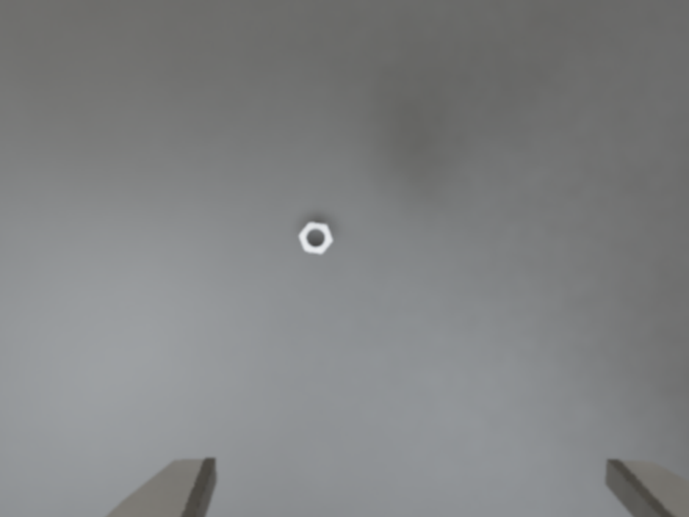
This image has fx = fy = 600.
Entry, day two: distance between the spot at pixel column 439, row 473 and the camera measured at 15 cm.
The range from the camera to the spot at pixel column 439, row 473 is 15 cm.
